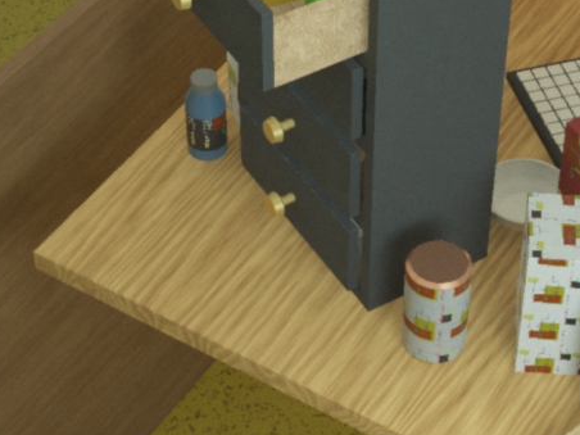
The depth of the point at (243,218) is 2.1 m.
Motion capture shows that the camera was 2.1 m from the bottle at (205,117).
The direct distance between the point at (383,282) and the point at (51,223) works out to 0.5 m.
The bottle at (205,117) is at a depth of 2.1 m.
